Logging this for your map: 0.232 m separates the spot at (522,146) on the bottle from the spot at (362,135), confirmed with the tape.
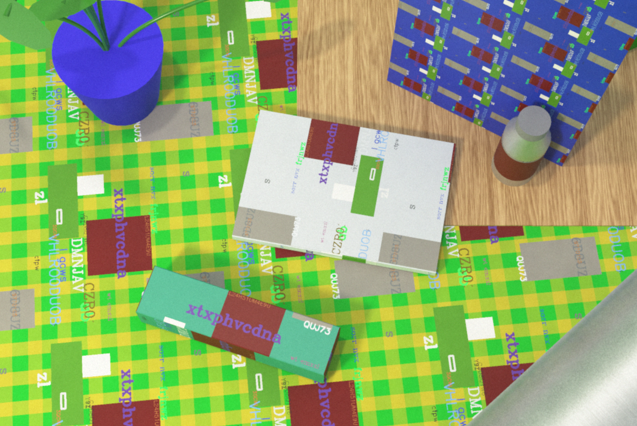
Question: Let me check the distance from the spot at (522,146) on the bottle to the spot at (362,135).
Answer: According to the information above, 0.232 m.

